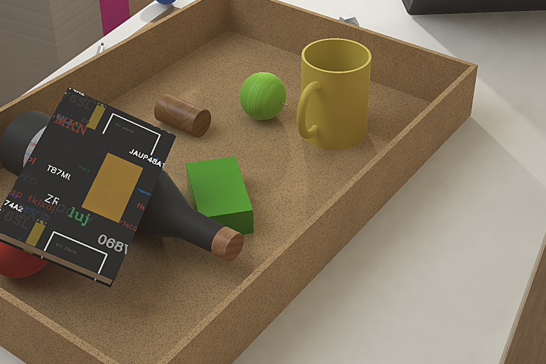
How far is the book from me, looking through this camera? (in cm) 82.3 cm
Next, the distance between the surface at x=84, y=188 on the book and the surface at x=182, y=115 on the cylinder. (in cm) 24.4 cm
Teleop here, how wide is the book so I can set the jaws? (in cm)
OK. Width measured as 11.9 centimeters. 11.9 cm
